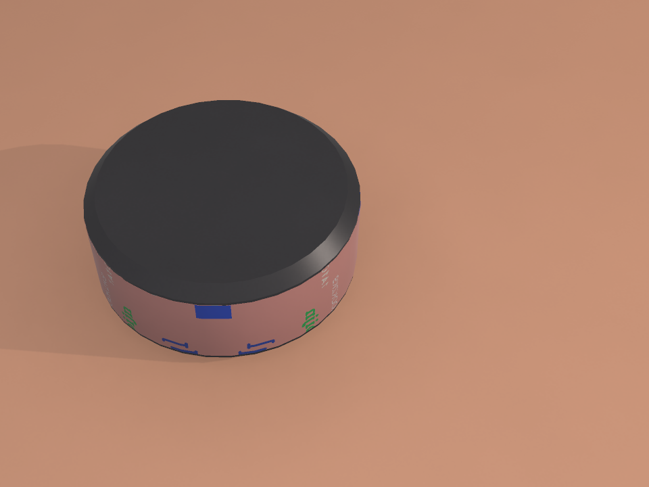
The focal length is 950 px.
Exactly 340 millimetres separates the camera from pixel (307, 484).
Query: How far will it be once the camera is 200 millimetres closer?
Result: 140 millimetres.
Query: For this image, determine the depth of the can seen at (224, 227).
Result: Approximately 358 millimetres.
